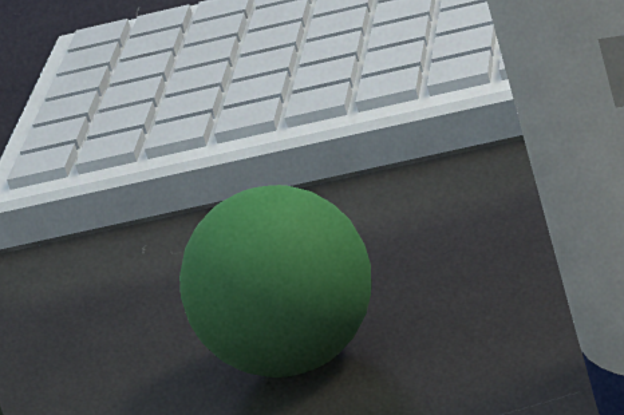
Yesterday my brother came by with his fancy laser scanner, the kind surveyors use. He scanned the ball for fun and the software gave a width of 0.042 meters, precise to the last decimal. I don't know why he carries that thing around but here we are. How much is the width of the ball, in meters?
0.042
